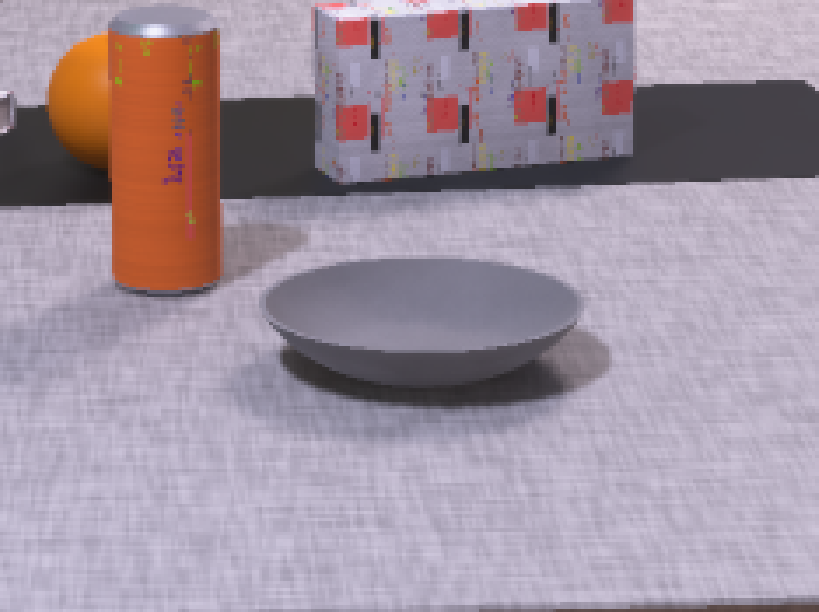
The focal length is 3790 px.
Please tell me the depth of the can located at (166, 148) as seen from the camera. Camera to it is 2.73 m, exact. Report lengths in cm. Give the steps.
Depth = 273.0 cm (given)
No estimate is needed, so the answer is 273.0 cm.
